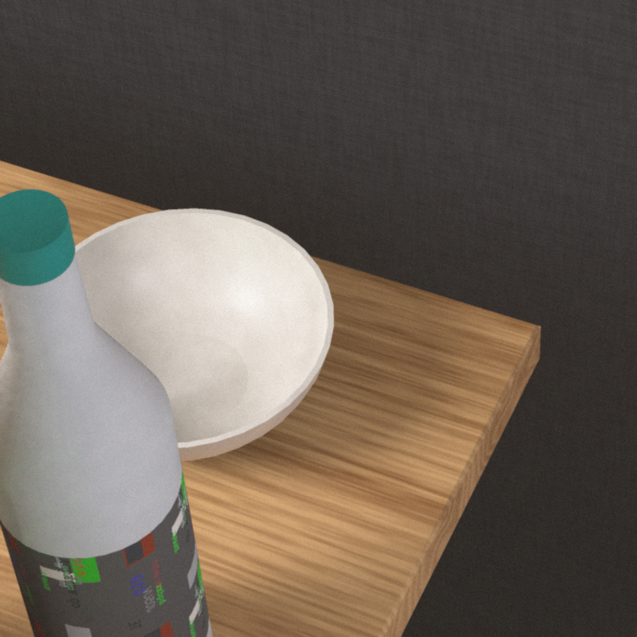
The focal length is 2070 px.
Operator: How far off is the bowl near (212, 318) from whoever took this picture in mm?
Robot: approximately 1068 millimeters
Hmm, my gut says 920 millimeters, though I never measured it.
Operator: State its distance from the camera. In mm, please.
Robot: approximately 1068 millimeters
